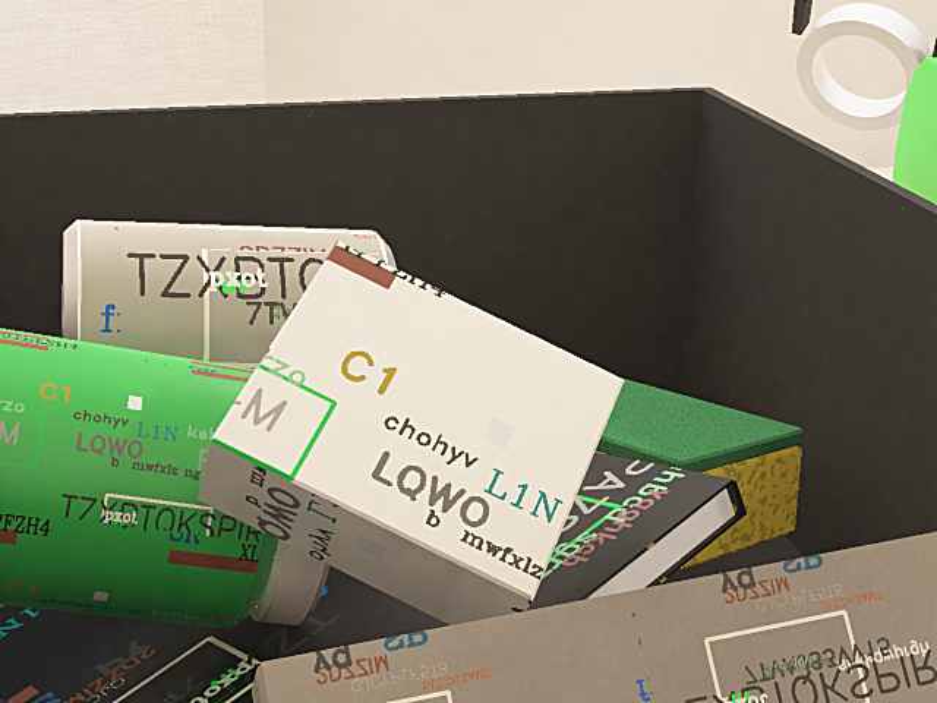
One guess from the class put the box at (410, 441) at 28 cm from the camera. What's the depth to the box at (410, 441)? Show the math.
Physical size ≈ 8.3 cm
Opposite edges: (257, 364), (566, 516)
Size in pixels = √((566 − 257)² + (516 − 364)²) = 344 px
Focal length ≈ 1440 px
Distance = focal length × physical size ÷ size in pixels = 1440 × 8.3 ÷ 344 = 34.7 cm
